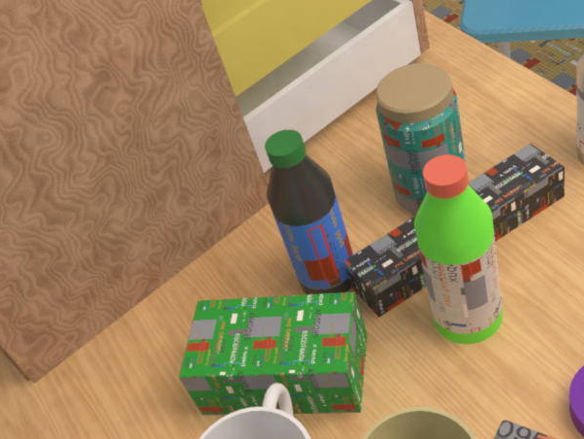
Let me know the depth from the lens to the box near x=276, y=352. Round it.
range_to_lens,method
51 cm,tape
51 cm
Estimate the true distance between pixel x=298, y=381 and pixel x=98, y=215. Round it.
18 cm
